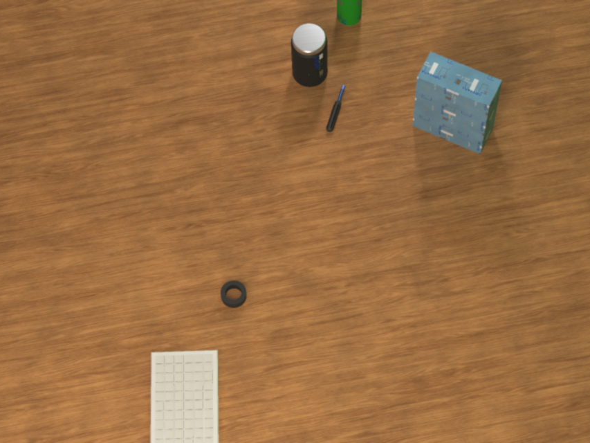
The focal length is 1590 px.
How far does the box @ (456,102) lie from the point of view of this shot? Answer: 3.15 m
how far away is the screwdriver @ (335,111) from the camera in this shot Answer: 3.33 m
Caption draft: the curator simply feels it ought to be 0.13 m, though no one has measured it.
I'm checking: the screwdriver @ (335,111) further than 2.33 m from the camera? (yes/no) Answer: Yes
